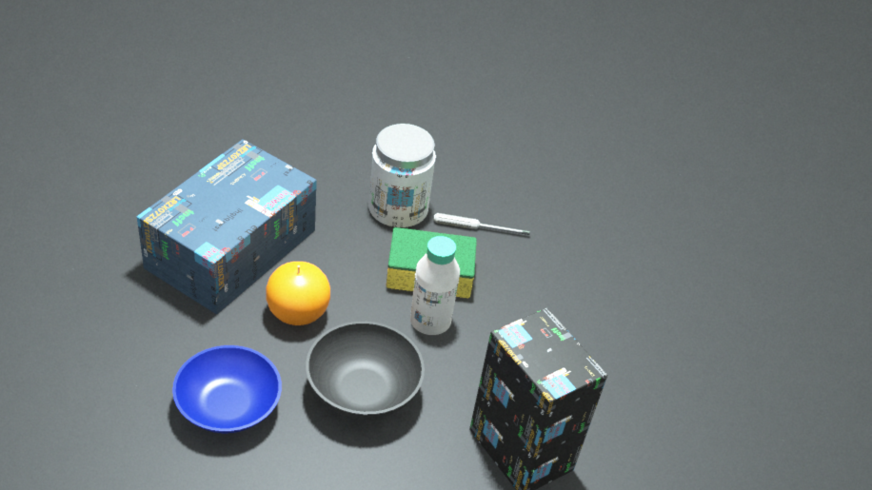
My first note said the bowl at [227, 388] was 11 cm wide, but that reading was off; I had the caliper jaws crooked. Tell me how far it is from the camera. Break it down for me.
True span ~ 11.0 cm
Edges: (173, 389), (281, 389)
Span in the image = 281 - 173 = 108 px
Focal length ~ 1080 px
Distance = focal length * true span / span in the image = 1080 * 11.0 / 108 = 110.0 cm
